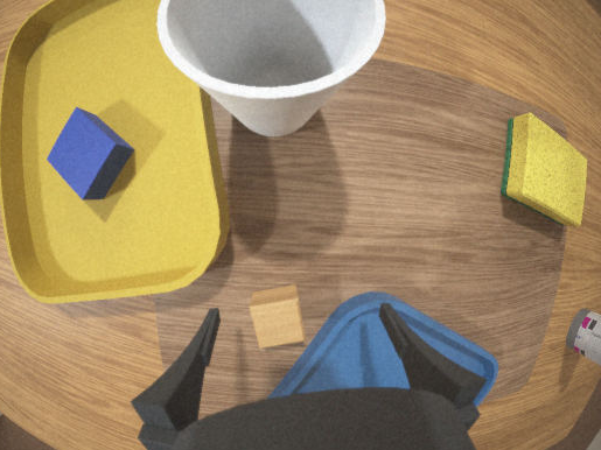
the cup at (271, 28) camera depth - 0.117 m
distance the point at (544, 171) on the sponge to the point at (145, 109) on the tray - 0.284 m
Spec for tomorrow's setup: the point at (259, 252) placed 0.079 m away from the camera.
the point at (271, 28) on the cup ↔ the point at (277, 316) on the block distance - 0.151 m
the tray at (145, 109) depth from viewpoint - 0.149 m
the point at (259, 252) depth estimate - 0.167 m
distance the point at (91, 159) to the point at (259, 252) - 0.118 m
